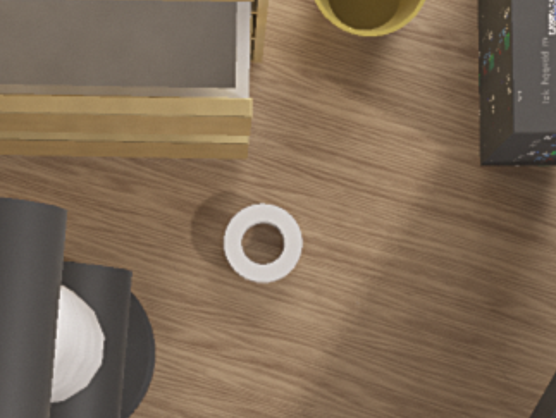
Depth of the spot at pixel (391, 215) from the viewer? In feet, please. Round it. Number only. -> 6
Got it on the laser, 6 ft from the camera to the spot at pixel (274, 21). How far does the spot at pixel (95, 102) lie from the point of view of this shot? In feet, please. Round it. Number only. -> 5
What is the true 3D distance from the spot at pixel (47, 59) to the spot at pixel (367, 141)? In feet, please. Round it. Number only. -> 1
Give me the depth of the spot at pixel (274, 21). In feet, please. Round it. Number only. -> 6
